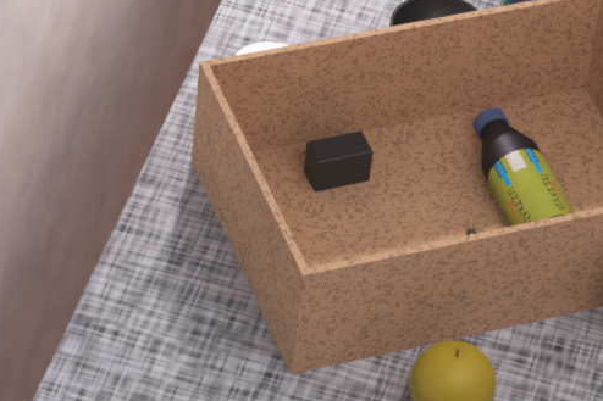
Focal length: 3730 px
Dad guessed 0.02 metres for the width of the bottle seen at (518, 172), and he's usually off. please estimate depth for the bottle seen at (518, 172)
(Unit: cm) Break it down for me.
Real size ≈ 5.2 cm
Opposite edges: (489, 183), (541, 154)
Size in the image = √((541 - 489)² + (183 - 154)²) = 60 px
Depth = focal length · real size / size in the image = 3730 · 5.2 / 60 = 323.3 cm
